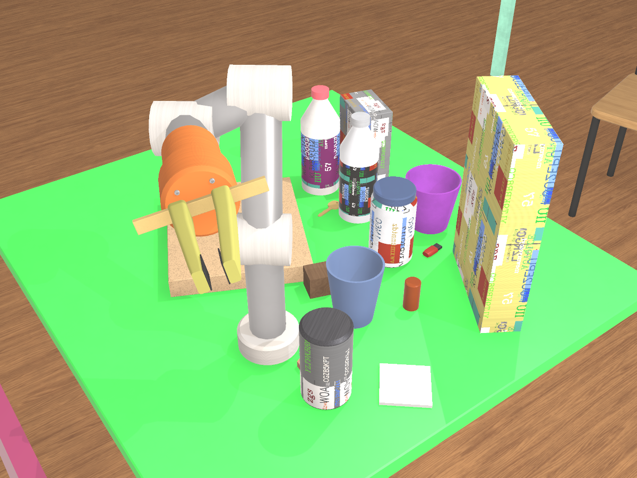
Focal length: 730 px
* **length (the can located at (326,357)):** 5.2 inches.
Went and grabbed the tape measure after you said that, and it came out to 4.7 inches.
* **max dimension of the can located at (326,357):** 4.7 inches.
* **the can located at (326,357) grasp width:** 2.3 inches.
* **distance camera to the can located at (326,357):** 30.4 inches.
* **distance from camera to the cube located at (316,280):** 37.9 inches.
